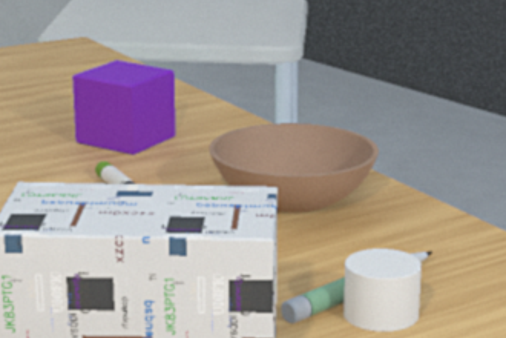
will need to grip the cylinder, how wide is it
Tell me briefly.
Just about 36 millimeters.
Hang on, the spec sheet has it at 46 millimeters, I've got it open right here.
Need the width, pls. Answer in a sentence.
You said it's 46 millimeters.
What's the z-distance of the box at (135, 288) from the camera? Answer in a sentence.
The depth is 741 millimeters.
